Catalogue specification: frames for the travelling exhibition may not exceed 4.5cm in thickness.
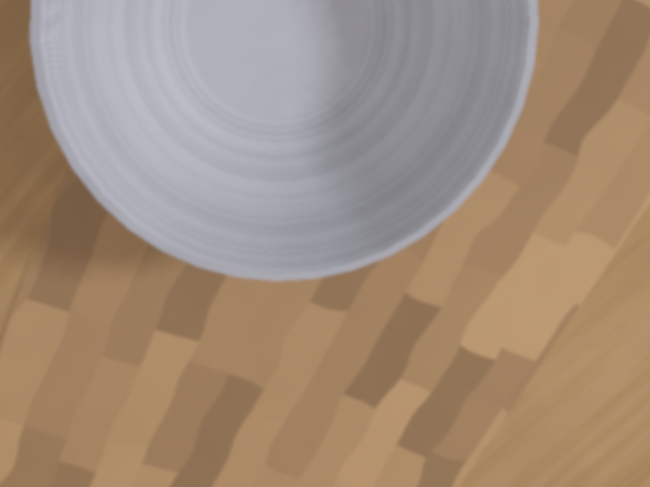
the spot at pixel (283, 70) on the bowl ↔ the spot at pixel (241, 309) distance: 10.7cm
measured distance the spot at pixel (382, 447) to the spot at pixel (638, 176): 17.2cm
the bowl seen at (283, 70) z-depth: 31.2cm
